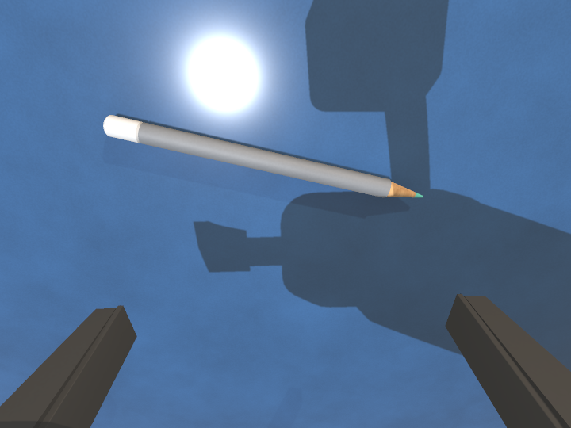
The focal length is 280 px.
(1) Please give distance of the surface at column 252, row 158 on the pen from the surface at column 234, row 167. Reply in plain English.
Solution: As the crow flies, the surface at column 252, row 158 on the pen to the surface at column 234, row 167 is 0.015 meters.
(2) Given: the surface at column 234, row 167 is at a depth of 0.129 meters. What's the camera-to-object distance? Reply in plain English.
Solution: Seen from the camera, the surface at column 234, row 167 lies at a depth of 0.129 meters.
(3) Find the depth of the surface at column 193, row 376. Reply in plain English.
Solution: Along the camera's viewing axis, the surface at column 193, row 376 is 0.198 meters out.
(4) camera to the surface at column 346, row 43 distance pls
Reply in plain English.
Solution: The camera sees the surface at column 346, row 43 at a depth of 0.107 meters.
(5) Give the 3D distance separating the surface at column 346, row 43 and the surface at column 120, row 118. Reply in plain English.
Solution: Between the surface at column 346, row 43 and the surface at column 120, row 118, the distance is 0.095 meters.
